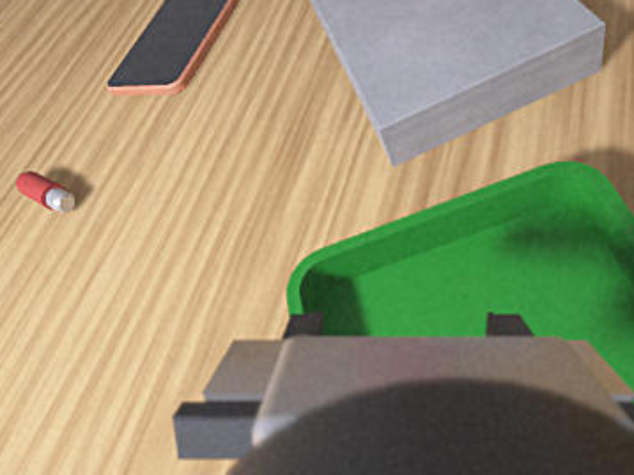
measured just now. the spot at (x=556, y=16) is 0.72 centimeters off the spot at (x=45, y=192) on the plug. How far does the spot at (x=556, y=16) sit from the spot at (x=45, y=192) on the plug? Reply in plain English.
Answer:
0.72 centimeters can't be right. It looks like about 30.4 centimeters.
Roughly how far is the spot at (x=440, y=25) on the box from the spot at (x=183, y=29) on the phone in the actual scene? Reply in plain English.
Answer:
I get 21.7 centimeters.
